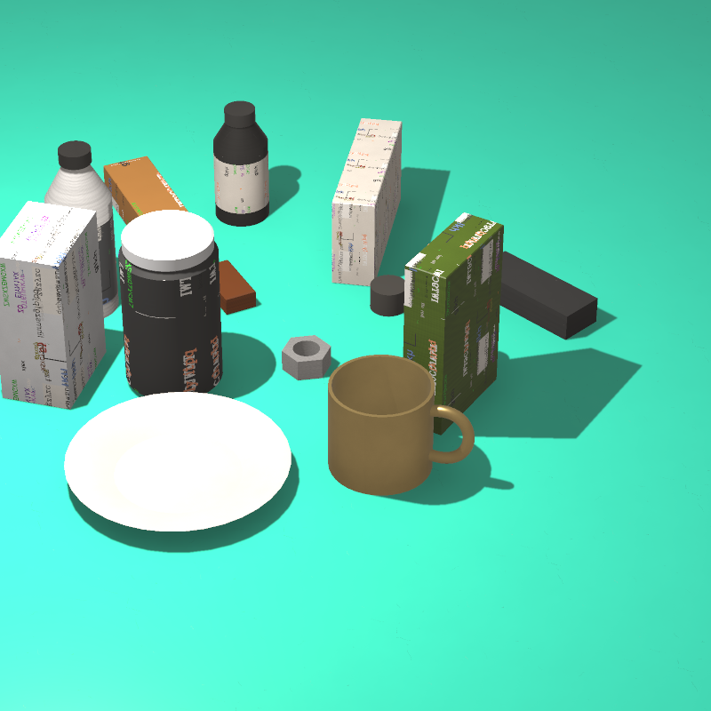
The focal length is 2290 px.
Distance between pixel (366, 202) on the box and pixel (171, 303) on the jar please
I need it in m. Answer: 0.26 m
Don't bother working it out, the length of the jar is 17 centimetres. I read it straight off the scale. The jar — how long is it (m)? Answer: 0.17 m
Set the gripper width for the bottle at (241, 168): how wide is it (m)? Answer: 0.06 m
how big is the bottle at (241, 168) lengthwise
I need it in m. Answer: 0.13 m
